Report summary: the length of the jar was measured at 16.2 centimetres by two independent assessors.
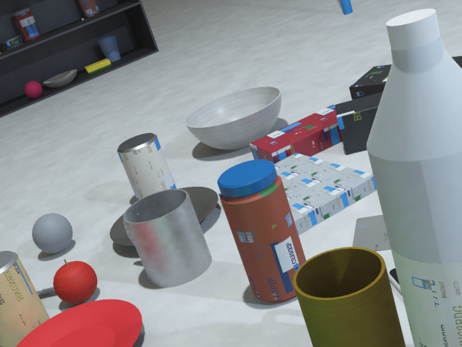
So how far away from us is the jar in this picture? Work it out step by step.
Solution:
Actual span = 16.2 cm (your figure)
Edges: (242, 162), (287, 300)
Span in pixels = √((287 - 242)² + (300 - 162)²) = 145 px
Focal length ≈ 640 px
Depth = focal length × actual span / span in pixels = 640 × 16.2 / 145 = 71.5 cm
